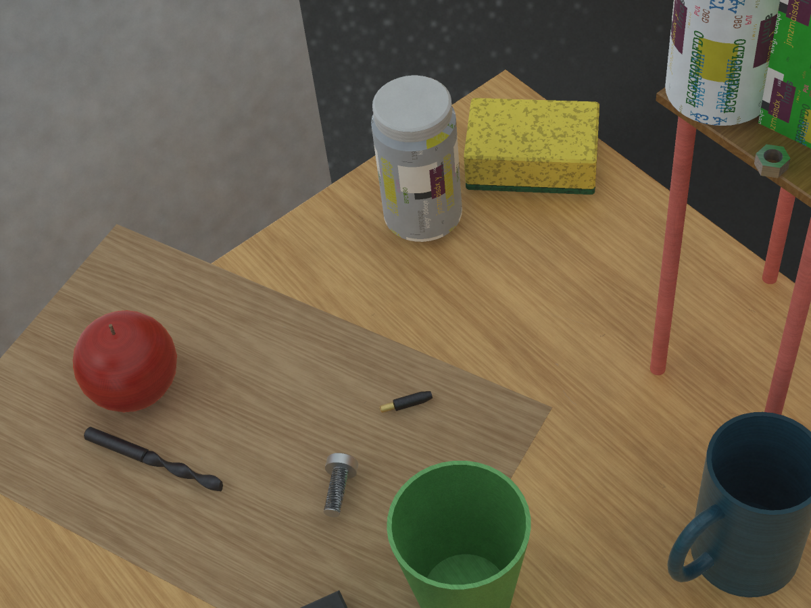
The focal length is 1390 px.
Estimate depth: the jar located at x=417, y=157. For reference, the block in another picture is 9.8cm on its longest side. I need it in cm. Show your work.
Real size ≈ 13.7 cm
Endpoints: (408, 75), (427, 241)
Apparent size = sqrt((427 - 408)^2 + (241 - 75)^2) = 167 px
Depth = focal length * real size / apparent size = 1390 * 13.7 / 167 = 114.0 cm
